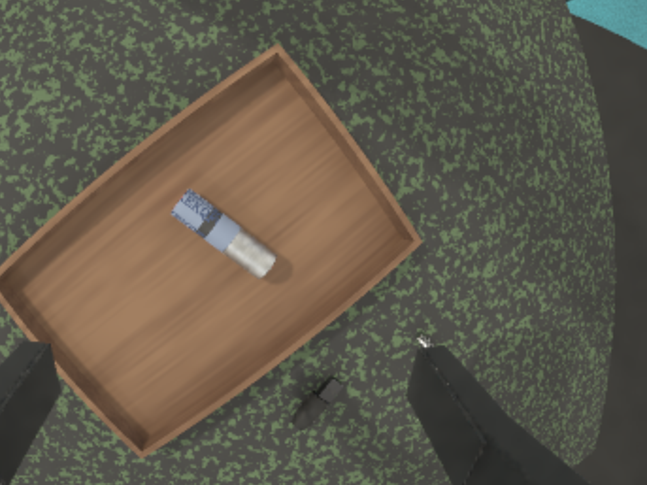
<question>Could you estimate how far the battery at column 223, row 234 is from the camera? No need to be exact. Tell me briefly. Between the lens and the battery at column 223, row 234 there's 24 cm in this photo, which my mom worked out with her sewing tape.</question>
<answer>According to the information above, 24 cm.</answer>
